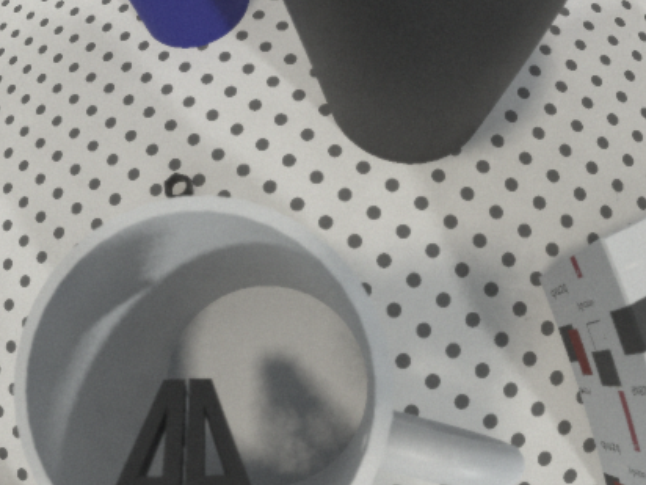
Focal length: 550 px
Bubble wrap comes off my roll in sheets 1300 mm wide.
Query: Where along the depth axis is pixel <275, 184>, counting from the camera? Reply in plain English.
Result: Somewhere near 195 mm.
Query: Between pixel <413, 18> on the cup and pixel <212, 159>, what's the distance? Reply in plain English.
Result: Close to 120 mm.
